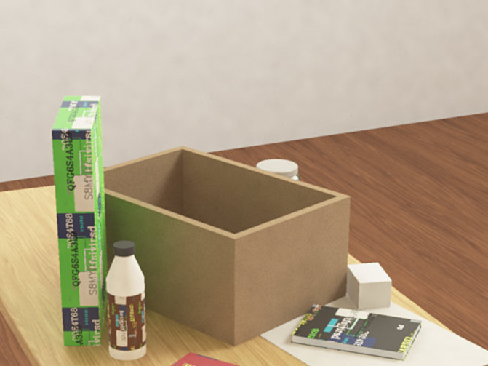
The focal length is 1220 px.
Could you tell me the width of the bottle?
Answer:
5 cm.
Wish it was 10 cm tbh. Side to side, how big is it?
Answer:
5 cm.
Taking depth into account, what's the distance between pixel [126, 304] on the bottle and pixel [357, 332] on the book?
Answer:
35 cm.
